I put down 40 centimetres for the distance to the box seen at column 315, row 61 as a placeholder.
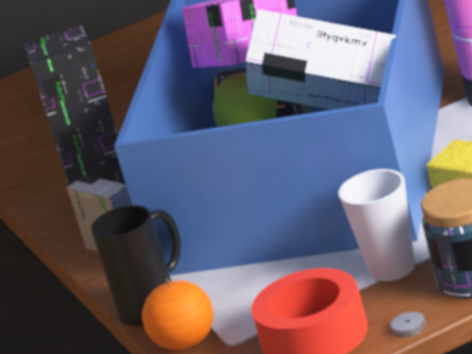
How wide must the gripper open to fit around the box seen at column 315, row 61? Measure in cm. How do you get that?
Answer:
Distance from the camera ≈ 282.4 cm
Endpoints: (248, 50), (382, 76)
Size in the image = √((382 − 248)² + (76 − 50)²) = 136 px
Focal length ≈ 2540 px
Actual size = distance from the camera × size in the image ÷ focal length = 282.4 × 136 ÷ 2540 = 15.1 cm
